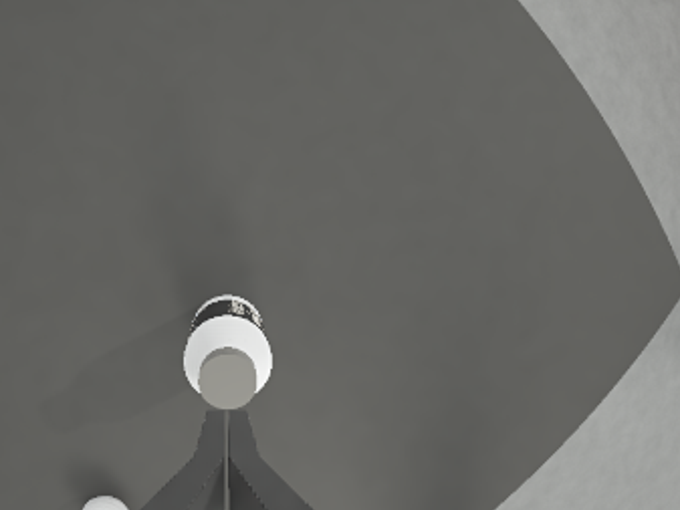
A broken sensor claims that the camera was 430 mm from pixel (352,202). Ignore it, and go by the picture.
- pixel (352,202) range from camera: 351 mm
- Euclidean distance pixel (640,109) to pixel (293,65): 1405 mm
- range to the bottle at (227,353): 238 mm
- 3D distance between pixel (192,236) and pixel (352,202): 114 mm
